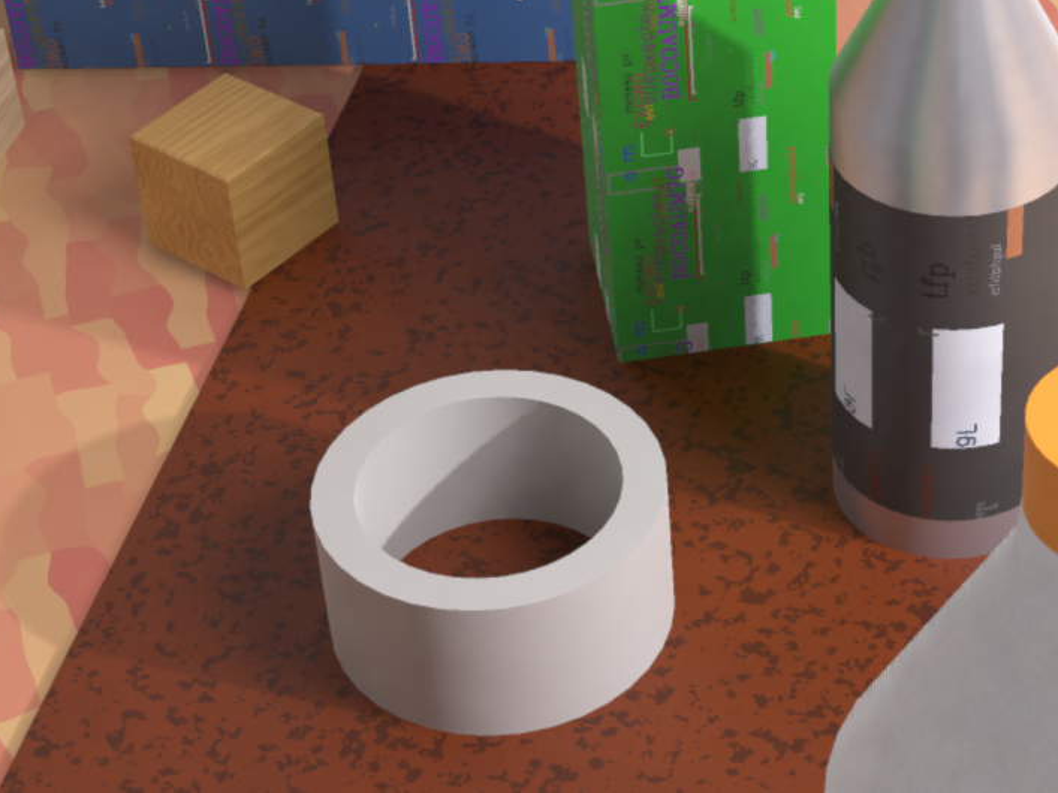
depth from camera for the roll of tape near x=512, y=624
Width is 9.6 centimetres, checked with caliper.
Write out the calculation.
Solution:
Actual span = 9.6 cm (given)
Edges: (322, 581), (668, 524)
Span in pixels = √((668 - 322)² + (581 - 524)²) = 351 px
Focal length ≈ 2760 px
Distance = focal length × actual span / span in pixels = 2760 × 9.6 / 351 = 75.5 cm
